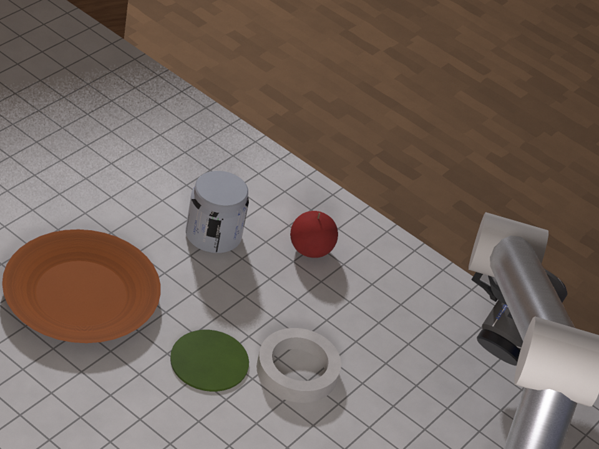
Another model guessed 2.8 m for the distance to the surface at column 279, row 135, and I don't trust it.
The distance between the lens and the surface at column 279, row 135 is 3.4 m.
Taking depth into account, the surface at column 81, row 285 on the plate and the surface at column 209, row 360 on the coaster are 0.2 m apart.
